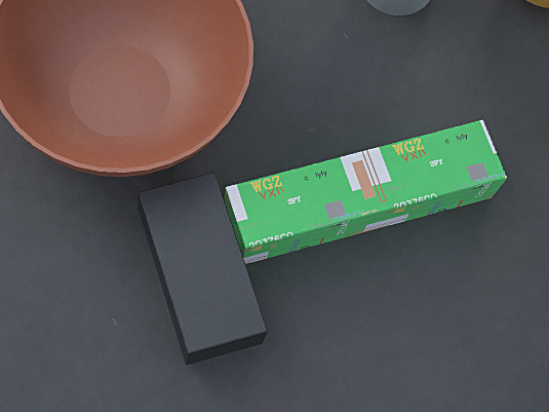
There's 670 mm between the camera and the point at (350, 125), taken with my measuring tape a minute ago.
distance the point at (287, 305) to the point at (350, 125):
112 mm.
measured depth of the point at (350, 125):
670 mm.
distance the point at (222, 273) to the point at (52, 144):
116 mm.
